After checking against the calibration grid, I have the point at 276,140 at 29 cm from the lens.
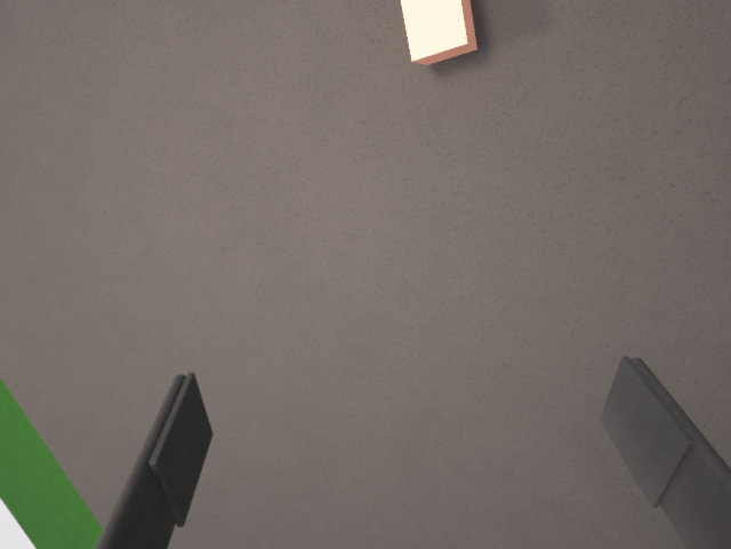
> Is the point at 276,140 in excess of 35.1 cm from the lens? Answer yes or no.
No.
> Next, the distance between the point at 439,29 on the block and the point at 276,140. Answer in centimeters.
About 12.7 cm.
